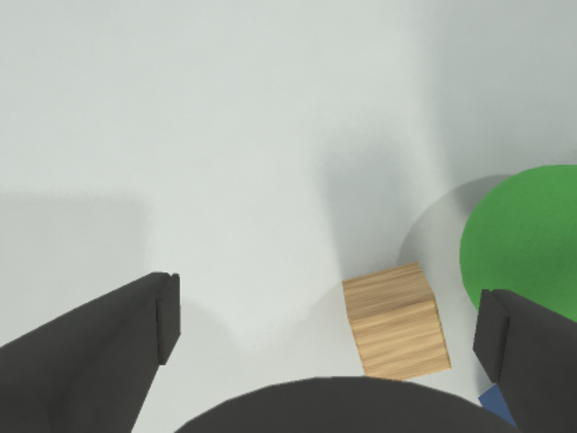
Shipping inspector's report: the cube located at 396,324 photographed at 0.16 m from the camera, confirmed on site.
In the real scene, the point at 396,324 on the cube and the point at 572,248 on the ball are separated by 0.057 m, point to point.
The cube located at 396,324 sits 0.16 m from the camera.
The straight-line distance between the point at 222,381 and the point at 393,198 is 0.099 m.
